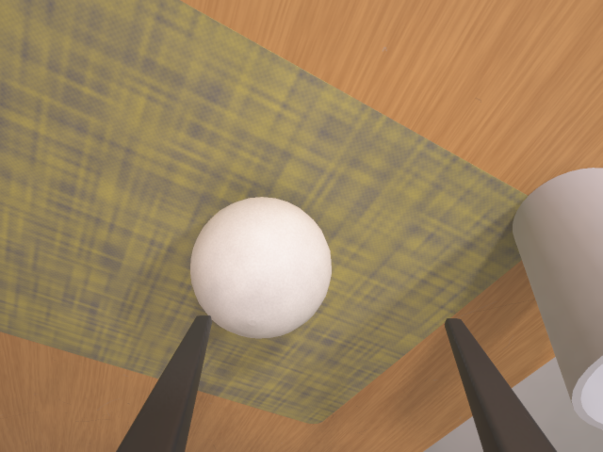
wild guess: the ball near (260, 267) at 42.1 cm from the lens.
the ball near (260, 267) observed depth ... 15.8 cm
